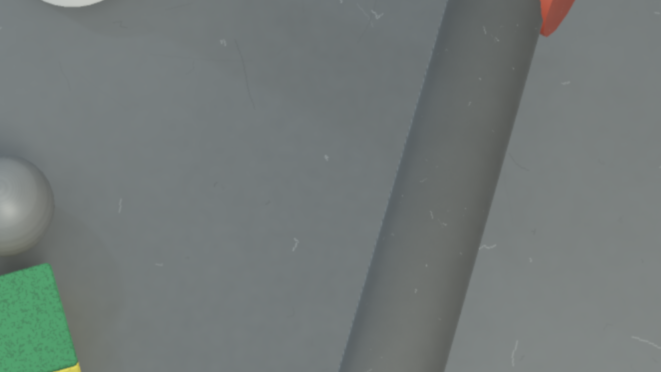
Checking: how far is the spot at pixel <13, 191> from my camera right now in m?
3.16 m
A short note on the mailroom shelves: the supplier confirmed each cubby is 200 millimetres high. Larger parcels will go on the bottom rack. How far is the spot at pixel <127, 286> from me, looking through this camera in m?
3.2 m
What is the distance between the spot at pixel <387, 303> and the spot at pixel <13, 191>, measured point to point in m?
0.34 m
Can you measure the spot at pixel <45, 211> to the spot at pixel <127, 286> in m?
0.07 m
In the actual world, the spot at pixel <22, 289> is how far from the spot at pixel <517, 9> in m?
0.35 m
